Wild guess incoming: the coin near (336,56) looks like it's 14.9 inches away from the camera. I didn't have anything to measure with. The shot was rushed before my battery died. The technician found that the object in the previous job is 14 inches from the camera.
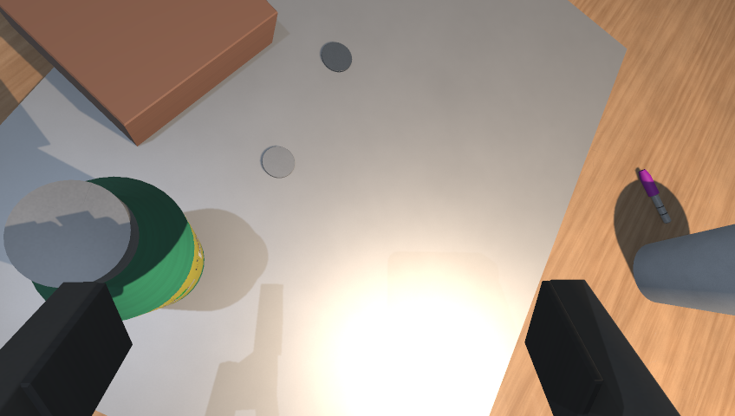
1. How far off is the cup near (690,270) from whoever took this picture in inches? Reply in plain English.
The depth at the cup near (690,270) is 13.3 inches.
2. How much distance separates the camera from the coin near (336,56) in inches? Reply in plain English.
The range from the camera to the coin near (336,56) is 13 inches.
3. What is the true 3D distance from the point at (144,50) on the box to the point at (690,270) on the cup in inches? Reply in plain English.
The 3D distance between the point at (144,50) on the box and the point at (690,270) on the cup comes to 16.6 inches.
